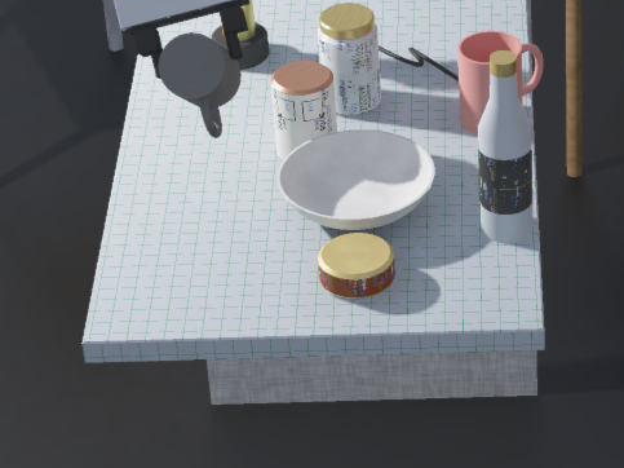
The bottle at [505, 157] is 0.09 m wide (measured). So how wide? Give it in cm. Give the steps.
Actual span = 9.0 cm (as stated)
No estimate is needed, so the answer is 9.0 cm.
